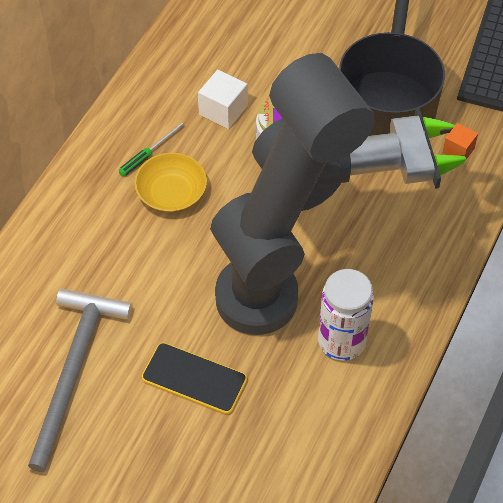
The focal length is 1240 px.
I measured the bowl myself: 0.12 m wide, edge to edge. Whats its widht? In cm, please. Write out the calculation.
Physical size = 12.0 cm (given)
No estimate is needed, so the answer is 12.0 cm.
